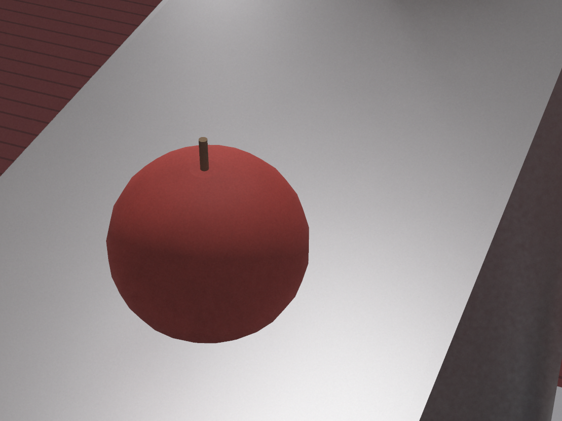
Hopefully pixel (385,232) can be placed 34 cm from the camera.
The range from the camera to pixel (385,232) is 44.1 cm.
